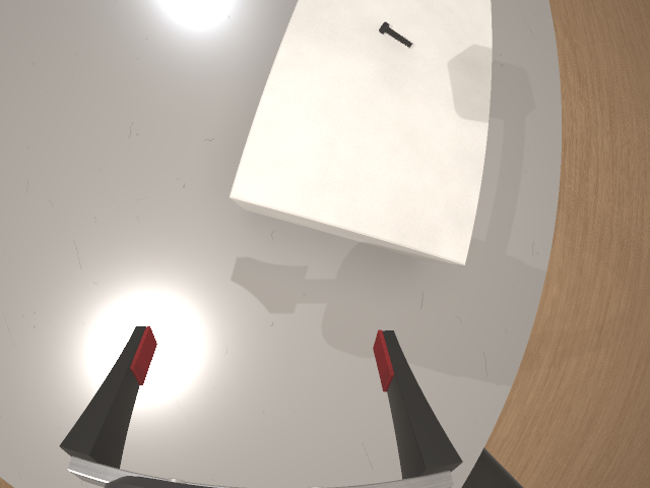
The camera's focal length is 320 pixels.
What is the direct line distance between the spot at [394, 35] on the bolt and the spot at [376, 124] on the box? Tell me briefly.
53 mm
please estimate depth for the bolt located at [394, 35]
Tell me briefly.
139 mm, roughly.
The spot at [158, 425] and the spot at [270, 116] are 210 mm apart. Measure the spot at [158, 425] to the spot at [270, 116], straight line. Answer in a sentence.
The answer is 210 mm.
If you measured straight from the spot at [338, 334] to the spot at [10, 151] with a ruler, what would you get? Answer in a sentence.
It comes to 293 mm.
